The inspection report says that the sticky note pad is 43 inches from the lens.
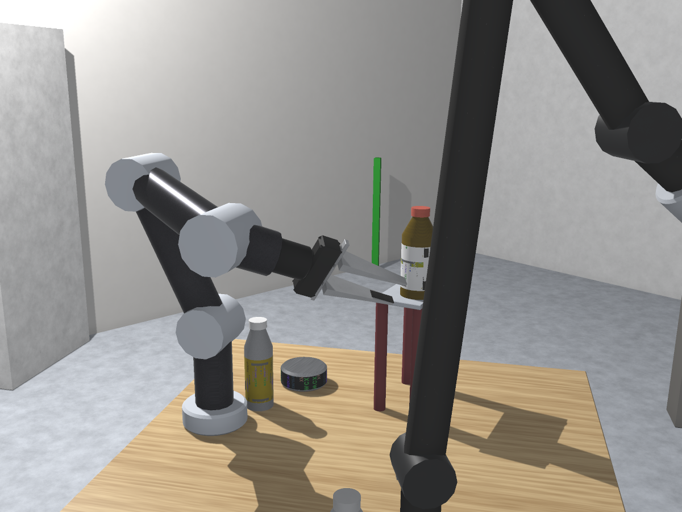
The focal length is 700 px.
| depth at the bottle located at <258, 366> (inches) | 45.9 |
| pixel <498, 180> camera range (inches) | 181.4 |
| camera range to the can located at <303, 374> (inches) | 49.3 |
